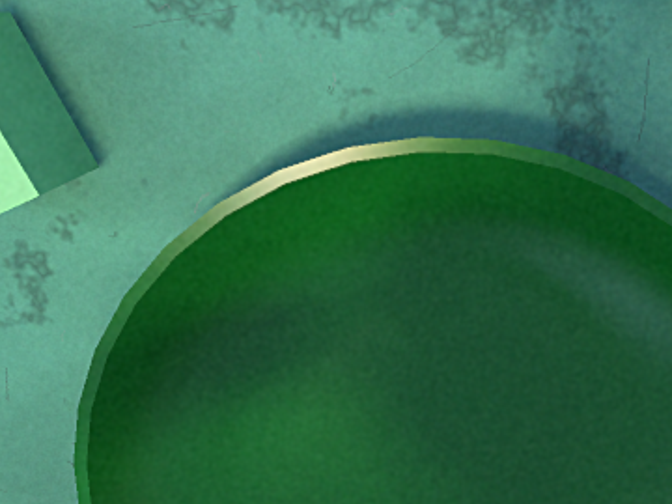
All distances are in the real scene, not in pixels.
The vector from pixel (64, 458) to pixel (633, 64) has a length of 19 cm.
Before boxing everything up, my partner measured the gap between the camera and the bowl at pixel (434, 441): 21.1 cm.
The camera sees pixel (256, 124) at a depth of 19.4 cm.
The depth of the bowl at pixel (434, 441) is 21.1 cm.
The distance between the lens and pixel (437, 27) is 18.3 cm.
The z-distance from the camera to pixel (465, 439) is 21 cm.
